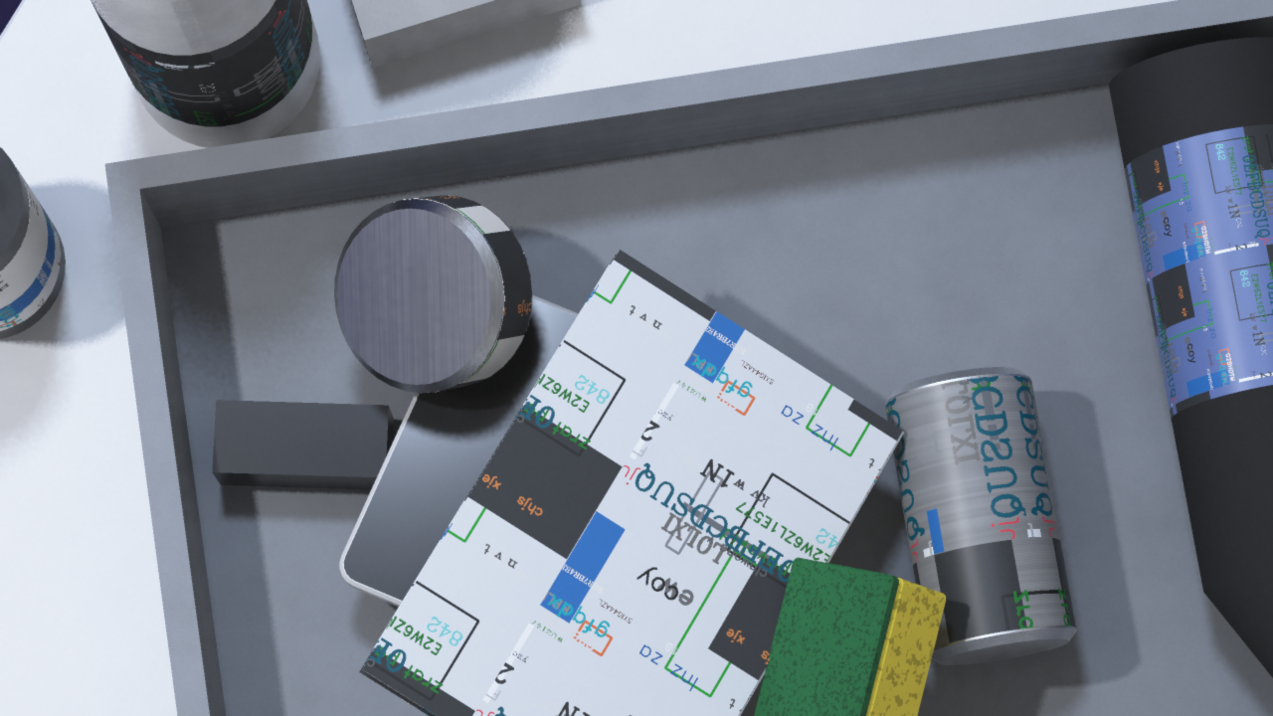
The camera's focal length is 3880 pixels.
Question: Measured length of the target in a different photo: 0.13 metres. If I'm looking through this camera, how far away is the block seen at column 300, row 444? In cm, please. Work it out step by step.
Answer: Physical size ≈ 7.8 cm
Endpoints: (214, 442), (390, 447)
Size in the image = √((390 - 214)² + (447 - 442)²) = 176 px
Distance = focal length · physical size / size in the image = 3880 · 7.8 / 176 = 172.0 cm
